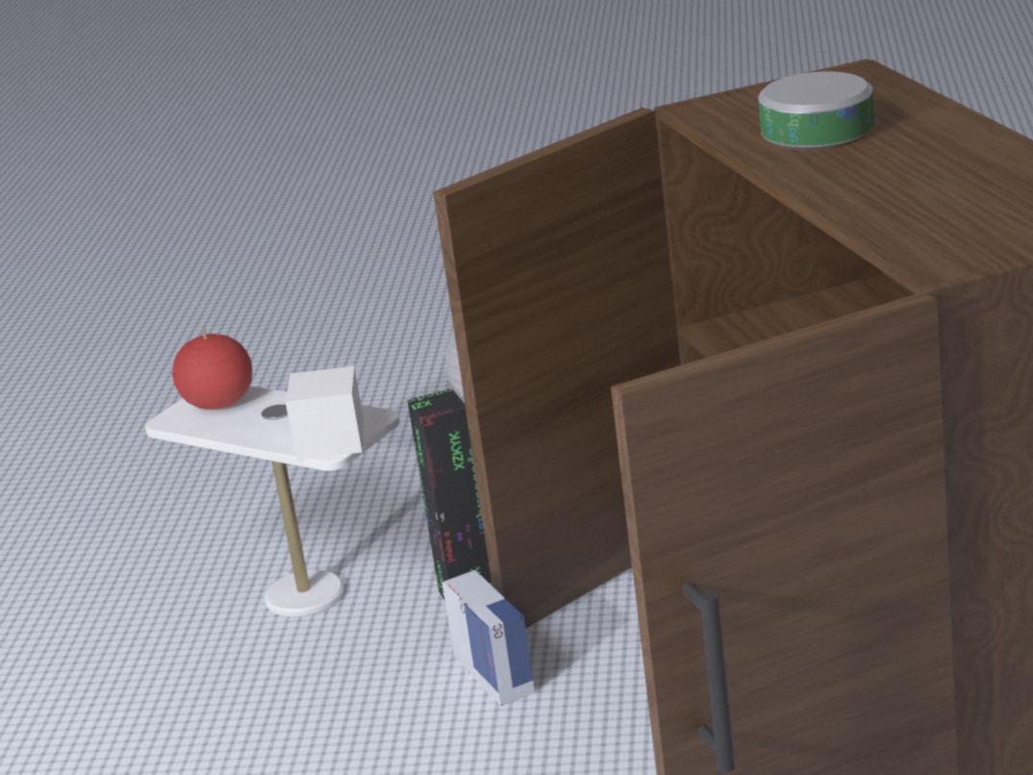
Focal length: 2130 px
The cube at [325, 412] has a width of 0.06 m.
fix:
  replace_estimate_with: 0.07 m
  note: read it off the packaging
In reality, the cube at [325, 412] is 0.07 m wide.
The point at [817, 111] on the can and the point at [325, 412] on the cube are 0.55 m apart.
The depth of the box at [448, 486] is 2.12 m.
